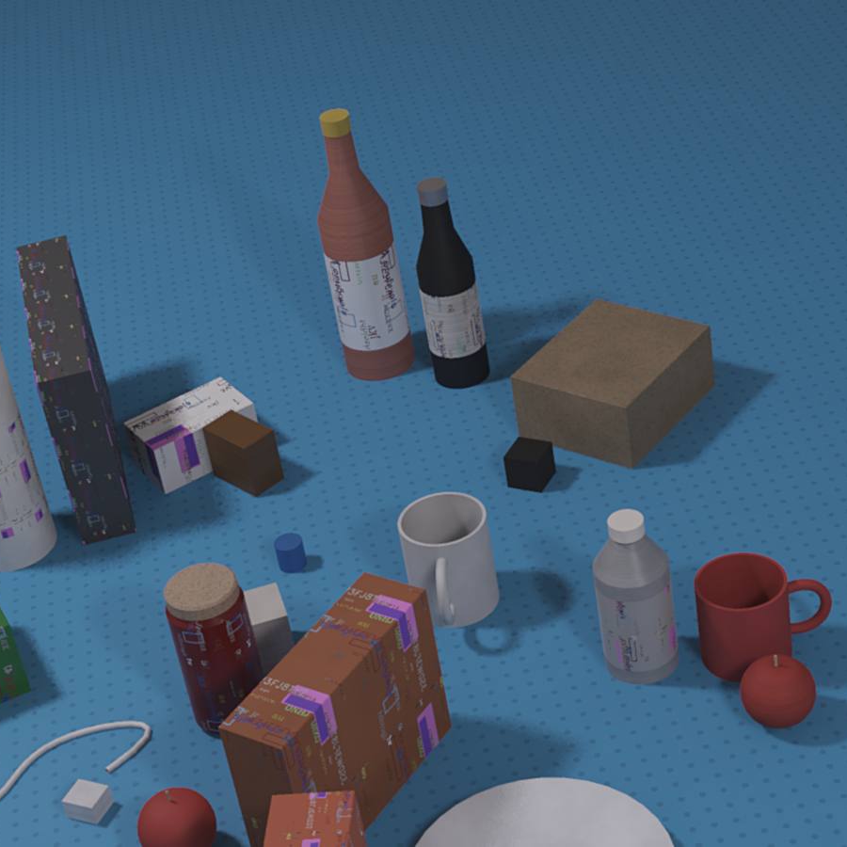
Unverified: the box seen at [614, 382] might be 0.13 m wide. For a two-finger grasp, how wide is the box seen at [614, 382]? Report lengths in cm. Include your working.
Distance from the camera ≈ 214.7 cm
Edge pixels: (527, 361), (696, 403)
Span in the image = √((696 - 527)² + (403 - 361)²) = 174 px
Focal length ≈ 2120 px
Physical span = distance from the camera × span in the image / focal length = 214.7 × 174 / 2120 = 17.6 cm
